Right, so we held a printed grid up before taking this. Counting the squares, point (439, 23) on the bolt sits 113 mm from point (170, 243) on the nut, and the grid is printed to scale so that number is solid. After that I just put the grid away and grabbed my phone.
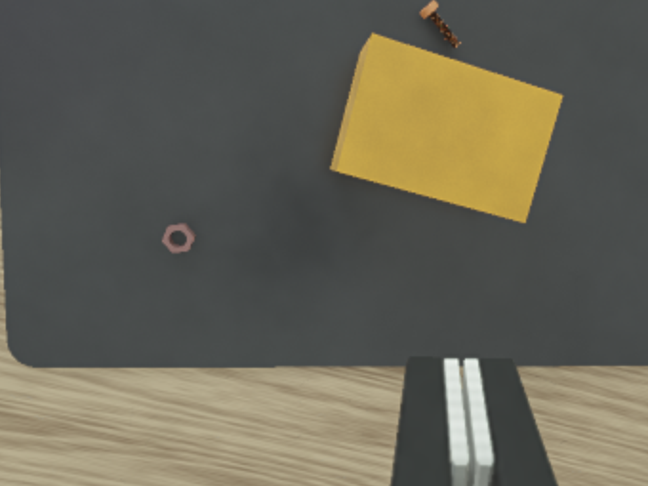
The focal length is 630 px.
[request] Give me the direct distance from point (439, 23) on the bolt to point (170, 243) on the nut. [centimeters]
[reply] 11.3 centimeters.
